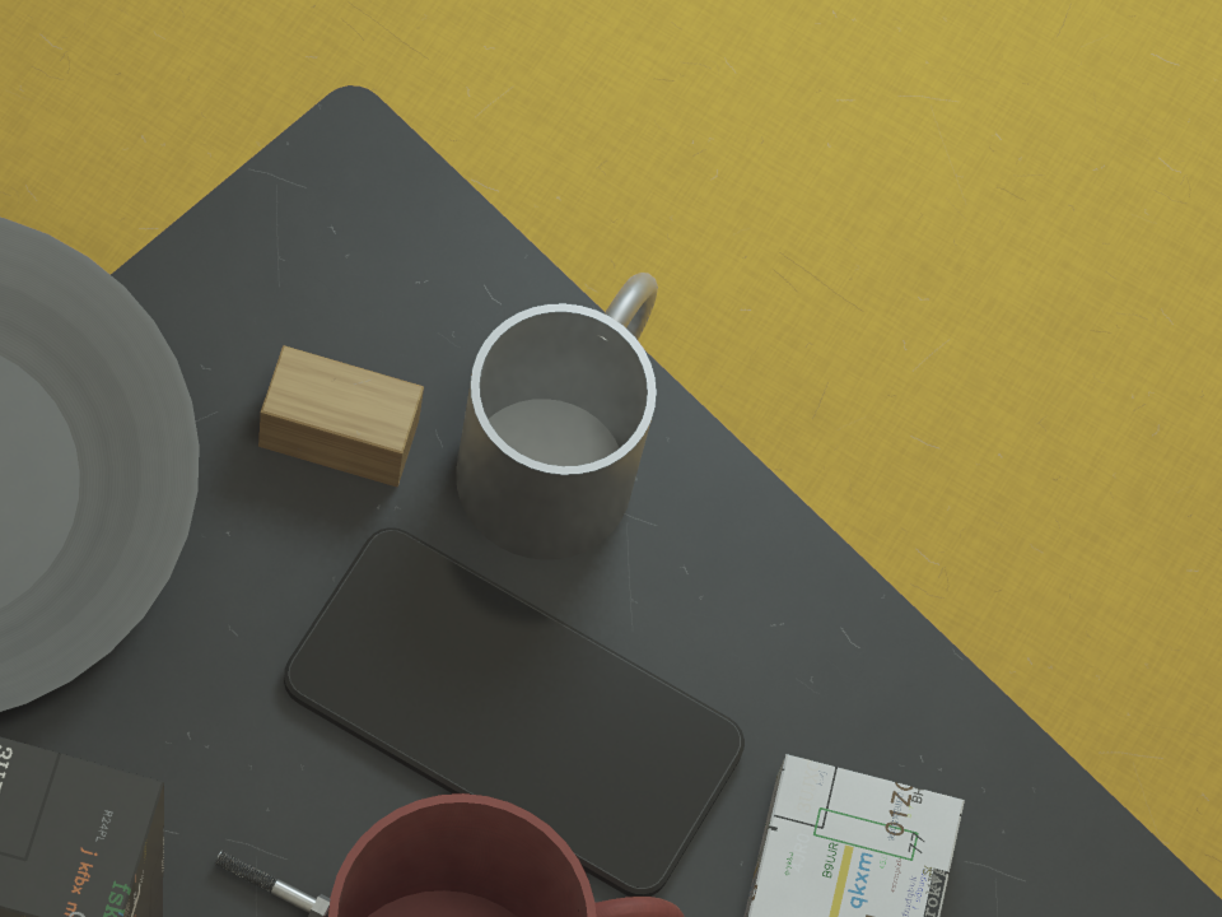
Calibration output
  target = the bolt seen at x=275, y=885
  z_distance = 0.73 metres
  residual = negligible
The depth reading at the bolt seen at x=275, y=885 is 0.73 metres.
